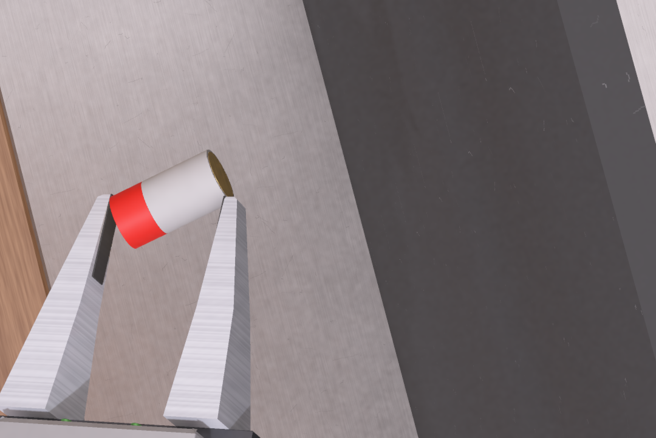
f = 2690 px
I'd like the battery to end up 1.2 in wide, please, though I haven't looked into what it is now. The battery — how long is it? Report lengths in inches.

Estimated 2.1 in.

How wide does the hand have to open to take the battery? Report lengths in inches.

I'd say 1 in.

